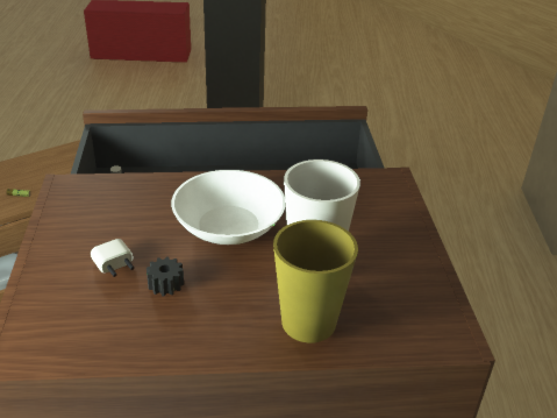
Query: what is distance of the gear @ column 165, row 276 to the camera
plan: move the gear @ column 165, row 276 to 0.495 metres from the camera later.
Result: 0.641 metres.
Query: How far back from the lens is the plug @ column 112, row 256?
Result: 0.664 metres.
